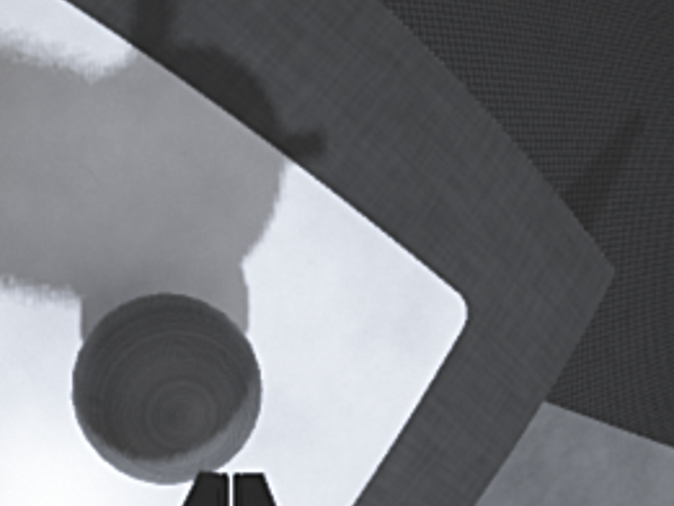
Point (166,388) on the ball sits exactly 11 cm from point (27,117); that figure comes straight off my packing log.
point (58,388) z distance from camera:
19 cm.
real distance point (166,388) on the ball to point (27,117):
11 cm.
